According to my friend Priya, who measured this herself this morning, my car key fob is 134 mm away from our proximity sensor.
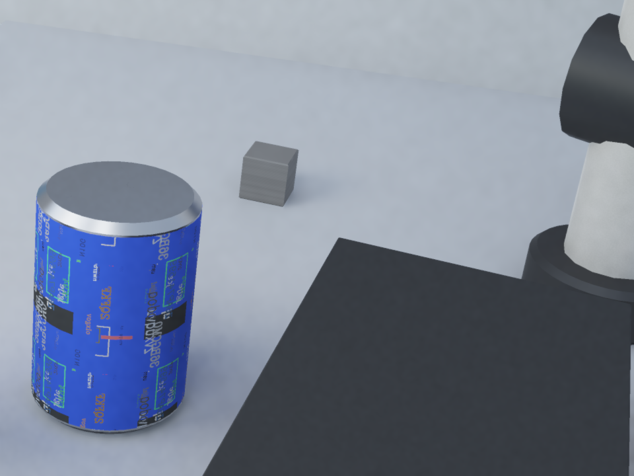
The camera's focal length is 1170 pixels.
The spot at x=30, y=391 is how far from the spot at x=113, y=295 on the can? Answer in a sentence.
The vector from the spot at x=113, y=295 on the can to the spot at x=30, y=391 has a length of 93 mm.

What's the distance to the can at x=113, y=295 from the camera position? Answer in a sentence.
Seen from the camera, the can at x=113, y=295 lies at a depth of 508 mm.

